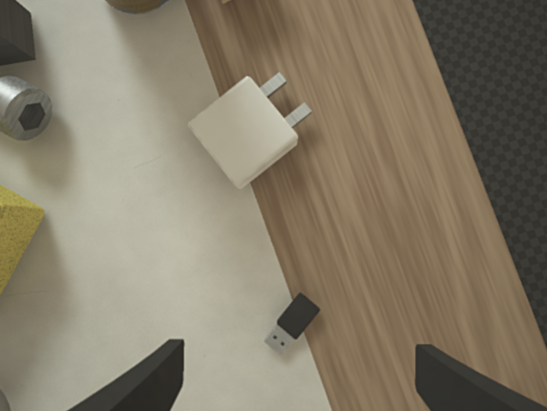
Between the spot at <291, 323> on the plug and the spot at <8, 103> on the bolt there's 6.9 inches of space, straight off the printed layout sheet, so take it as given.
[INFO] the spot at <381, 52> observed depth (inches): 7.9
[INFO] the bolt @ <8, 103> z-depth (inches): 6.9
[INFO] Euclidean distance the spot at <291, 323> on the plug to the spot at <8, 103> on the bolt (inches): 6.9
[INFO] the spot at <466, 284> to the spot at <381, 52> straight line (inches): 5.1
